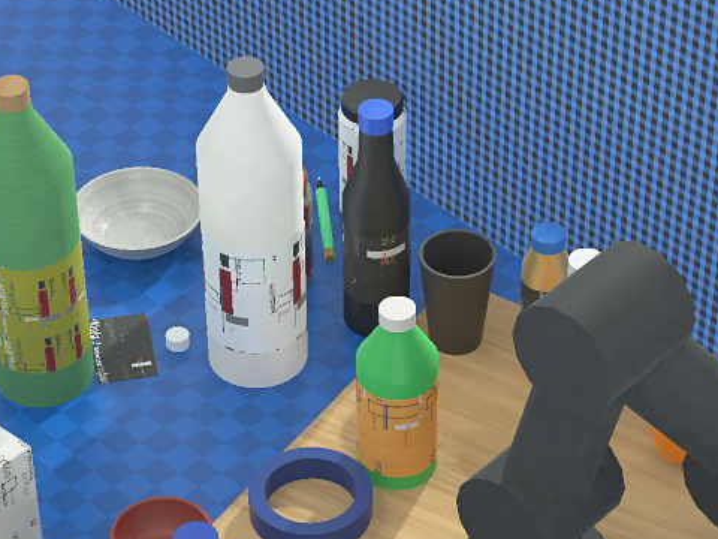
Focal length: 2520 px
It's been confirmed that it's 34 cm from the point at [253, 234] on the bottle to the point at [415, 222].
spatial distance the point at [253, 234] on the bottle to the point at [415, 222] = 34 cm
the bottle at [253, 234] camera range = 223 cm
